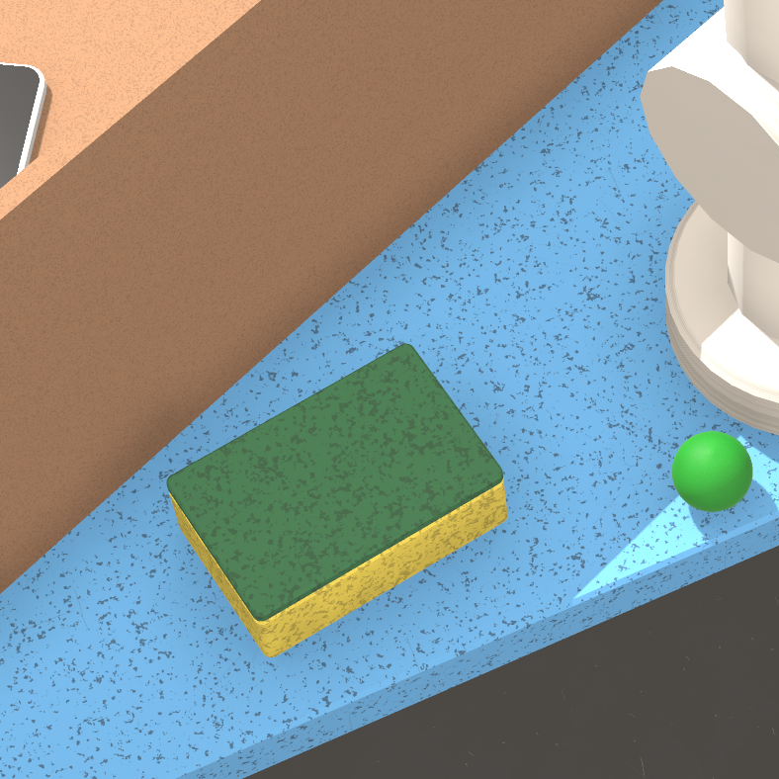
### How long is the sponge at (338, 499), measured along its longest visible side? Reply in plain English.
The true length of the sponge at (338, 499), not its pixel size, is 12 cm.

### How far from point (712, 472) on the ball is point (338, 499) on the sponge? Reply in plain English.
A string stretched from point (338, 499) on the sponge to point (712, 472) on the ball would measure 15 cm.

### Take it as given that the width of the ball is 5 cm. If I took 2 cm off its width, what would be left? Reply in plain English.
It works out to 3 cm.

